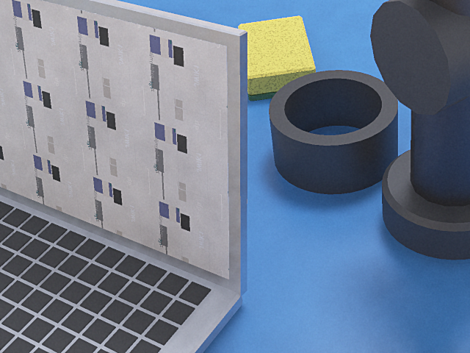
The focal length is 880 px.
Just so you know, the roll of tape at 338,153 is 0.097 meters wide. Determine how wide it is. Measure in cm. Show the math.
Physical span = 9.7 cm (as stated)
Answer: 9.7 cm
